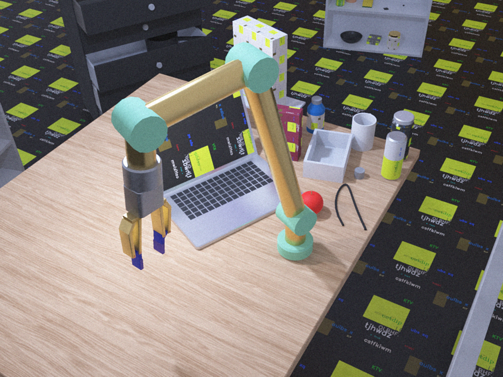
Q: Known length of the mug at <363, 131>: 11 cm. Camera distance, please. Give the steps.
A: Real span ~ 11.0 cm, as given
Edge pixels: (360, 151), (365, 113)
Span in pixels = sqrt((365 - 360)**2 + (151 - 113)**2) = 38 px
Focal length ~ 570 px
Distance from the camera = focal length * real span / span in pixels = 570 * 11.0 / 38 = 165.0 cm
